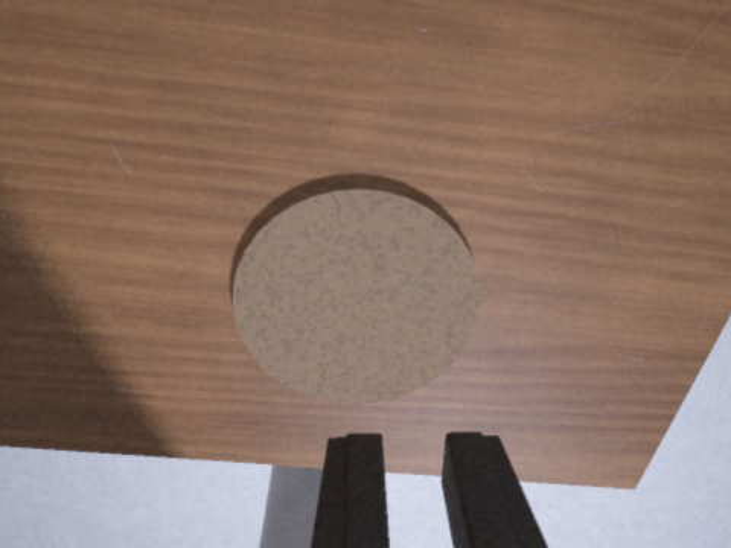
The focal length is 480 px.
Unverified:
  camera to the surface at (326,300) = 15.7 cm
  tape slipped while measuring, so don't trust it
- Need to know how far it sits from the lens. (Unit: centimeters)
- About 18.1 cm.
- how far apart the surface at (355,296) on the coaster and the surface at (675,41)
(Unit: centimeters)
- About 13.1 cm.
